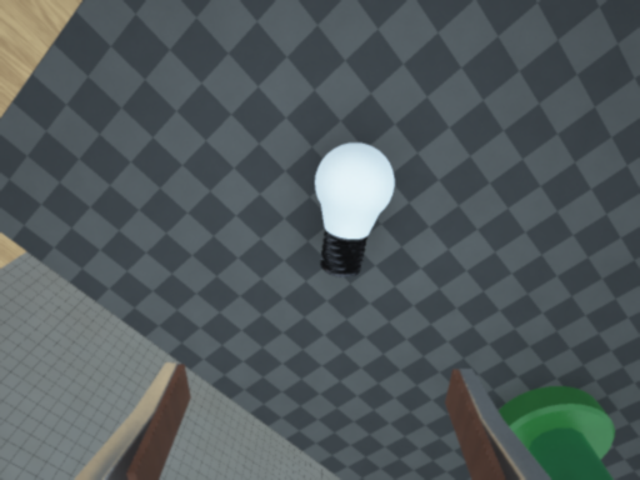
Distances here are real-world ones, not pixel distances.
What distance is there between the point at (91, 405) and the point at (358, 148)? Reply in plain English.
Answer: The straight-line distance between the point at (91, 405) and the point at (358, 148) is 571 millimeters.
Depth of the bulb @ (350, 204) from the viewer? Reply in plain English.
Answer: The z-distance from the camera to the bulb @ (350, 204) is 189 millimeters.
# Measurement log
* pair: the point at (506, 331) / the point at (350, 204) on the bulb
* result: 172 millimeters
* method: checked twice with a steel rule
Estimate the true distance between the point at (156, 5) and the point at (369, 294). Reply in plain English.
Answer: The 3D distance between the point at (156, 5) and the point at (369, 294) comes to 208 millimeters.
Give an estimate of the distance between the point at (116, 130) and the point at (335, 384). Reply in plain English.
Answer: A straight line from the point at (116, 130) to the point at (335, 384) would be 237 millimeters long.
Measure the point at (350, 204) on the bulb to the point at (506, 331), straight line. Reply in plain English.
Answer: The Euclidean distance from the point at (350, 204) on the bulb to the point at (506, 331) measures 172 millimeters.
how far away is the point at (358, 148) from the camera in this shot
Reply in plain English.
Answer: The depth at the point at (358, 148) is 190 millimeters.
